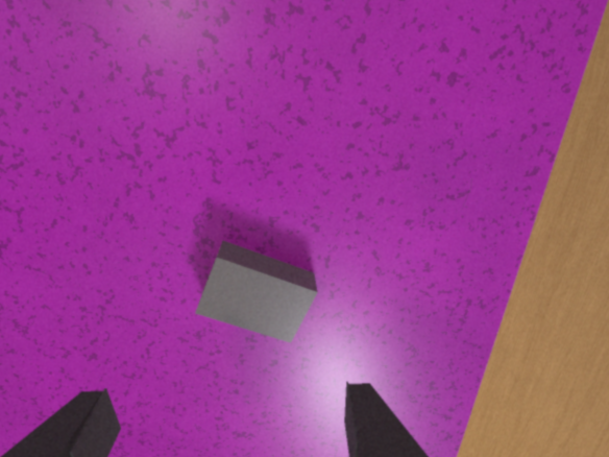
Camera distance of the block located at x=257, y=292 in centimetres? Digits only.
19.3
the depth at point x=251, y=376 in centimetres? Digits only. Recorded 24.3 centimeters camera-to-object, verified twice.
24.3
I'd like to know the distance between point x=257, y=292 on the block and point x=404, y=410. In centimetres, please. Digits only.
15.9
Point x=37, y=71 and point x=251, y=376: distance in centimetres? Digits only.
20.8
